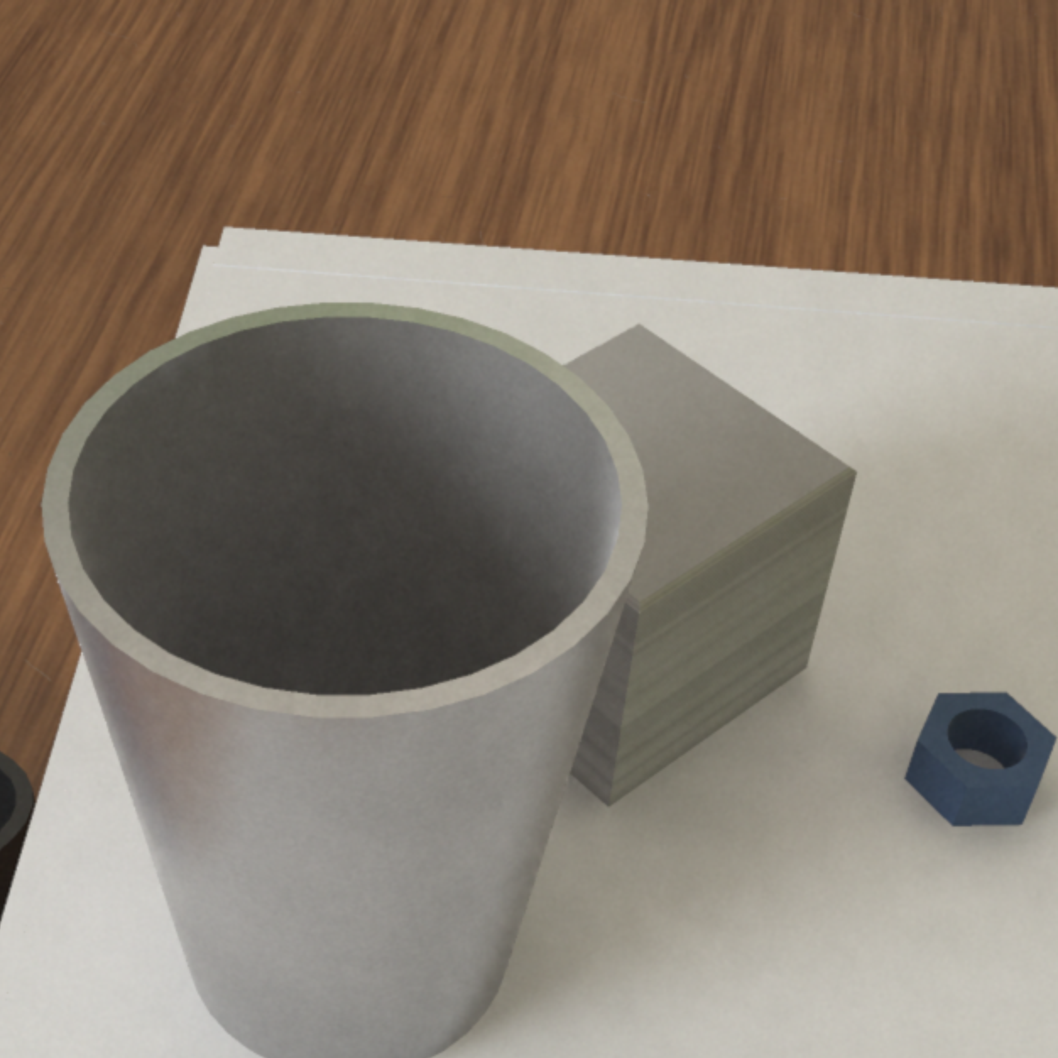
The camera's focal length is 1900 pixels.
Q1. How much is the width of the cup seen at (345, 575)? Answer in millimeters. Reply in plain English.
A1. I'd estimate 64 mm.

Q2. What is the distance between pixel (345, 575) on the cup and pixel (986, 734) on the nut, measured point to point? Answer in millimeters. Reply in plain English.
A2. About 113 mm.

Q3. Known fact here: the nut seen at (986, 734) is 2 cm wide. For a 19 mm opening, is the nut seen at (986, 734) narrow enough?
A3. Nope.

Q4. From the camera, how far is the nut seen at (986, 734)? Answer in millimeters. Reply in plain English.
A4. 326 mm.

